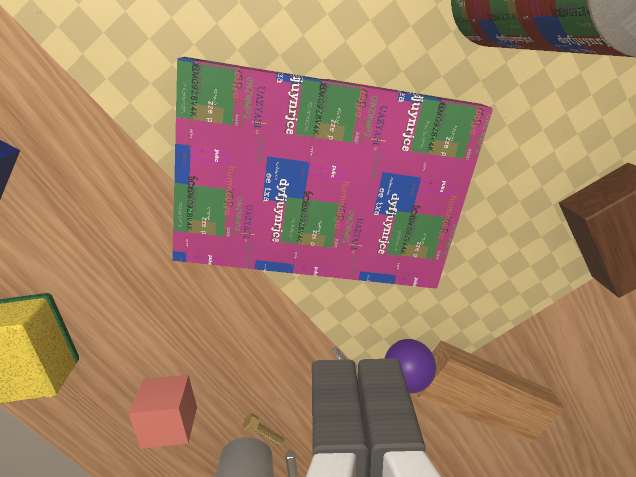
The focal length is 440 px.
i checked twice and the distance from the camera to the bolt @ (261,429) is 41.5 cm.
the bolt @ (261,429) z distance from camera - 41.5 cm
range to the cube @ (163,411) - 35.9 cm
